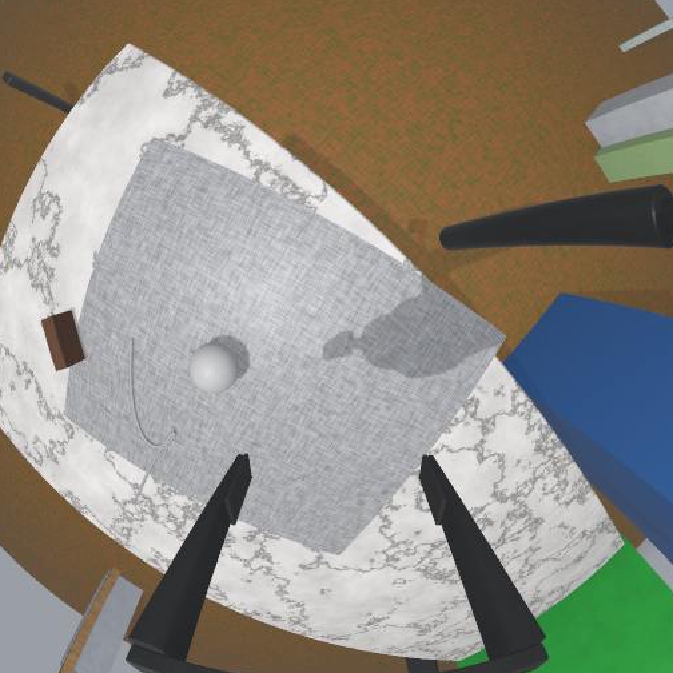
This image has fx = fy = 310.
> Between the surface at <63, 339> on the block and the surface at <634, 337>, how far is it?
Straight line: 1243 mm.
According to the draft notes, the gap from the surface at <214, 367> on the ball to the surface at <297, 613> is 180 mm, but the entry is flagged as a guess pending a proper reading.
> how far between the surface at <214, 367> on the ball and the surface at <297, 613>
I get 453 mm.
